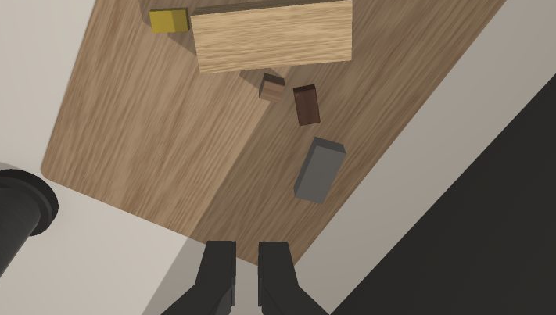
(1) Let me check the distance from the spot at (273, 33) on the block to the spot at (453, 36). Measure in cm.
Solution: 18.6
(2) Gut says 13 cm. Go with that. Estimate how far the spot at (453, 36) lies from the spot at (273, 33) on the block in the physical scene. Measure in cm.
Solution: 18.6
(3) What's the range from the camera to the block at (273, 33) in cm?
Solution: 39.1
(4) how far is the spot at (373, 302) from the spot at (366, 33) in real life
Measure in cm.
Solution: 68
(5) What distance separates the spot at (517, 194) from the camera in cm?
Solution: 72.8
